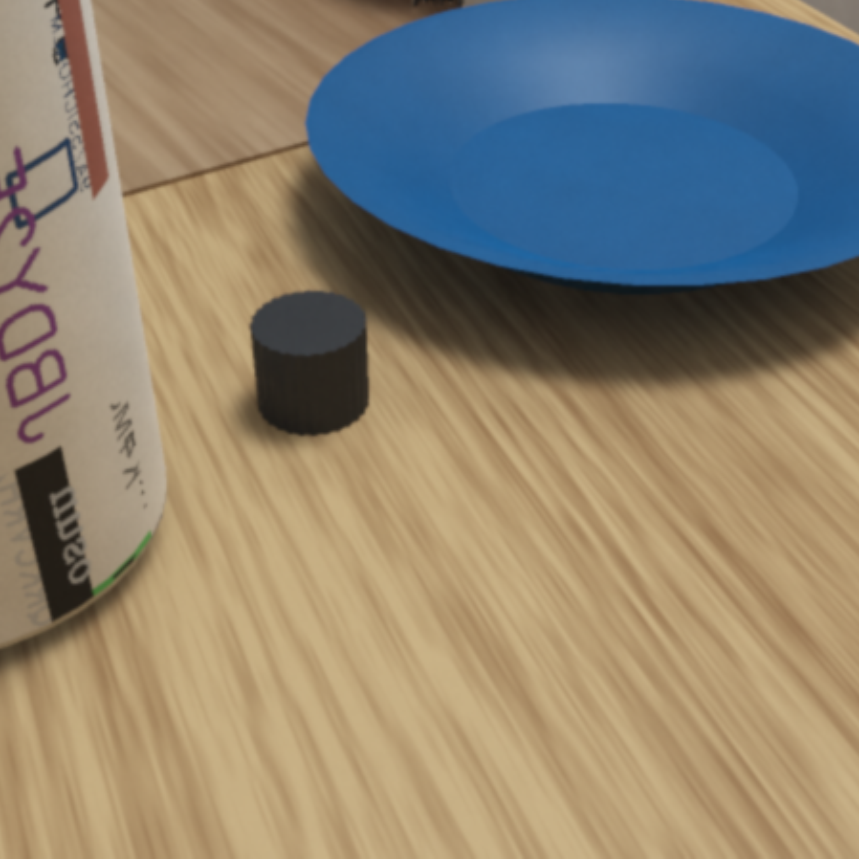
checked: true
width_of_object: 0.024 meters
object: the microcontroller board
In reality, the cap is 0.02 meters wide.
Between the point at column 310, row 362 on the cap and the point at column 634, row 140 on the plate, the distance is 0.13 meters.
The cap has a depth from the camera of 0.23 meters.
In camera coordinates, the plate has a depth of 0.32 meters.
